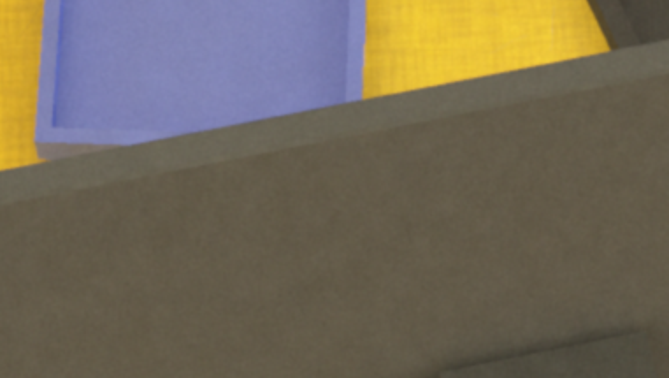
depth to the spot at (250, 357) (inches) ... 39
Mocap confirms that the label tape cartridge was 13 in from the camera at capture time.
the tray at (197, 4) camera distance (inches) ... 53.9
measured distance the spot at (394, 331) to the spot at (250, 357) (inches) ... 1.5
